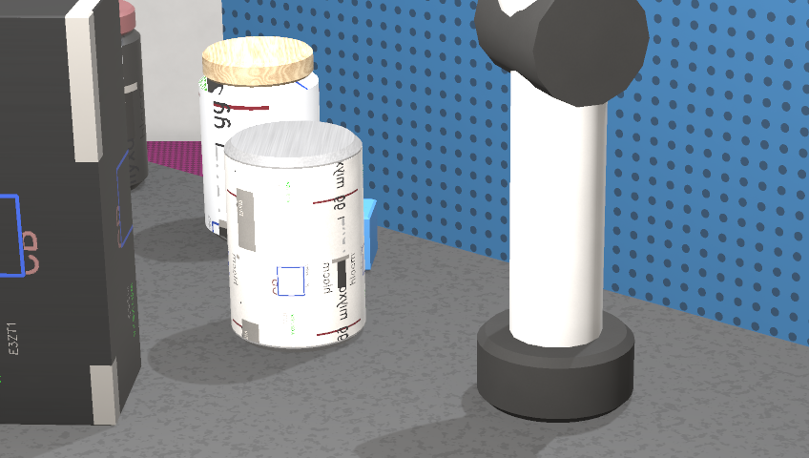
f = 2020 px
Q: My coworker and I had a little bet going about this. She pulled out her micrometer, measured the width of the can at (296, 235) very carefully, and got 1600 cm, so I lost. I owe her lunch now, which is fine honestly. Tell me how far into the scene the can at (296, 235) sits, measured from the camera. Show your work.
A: 1600 cm can't be right, so I'll go by the picture.
Actual span ≈ 7.3 cm
Edge pixels: (227, 238), (363, 234)
Span in pixels = √((363 - 227)² + (238 - 234)²) = 136 px
Depth = focal length × actual span / span in pixels = 2020 × 7.3 / 136 = 108.4 cm
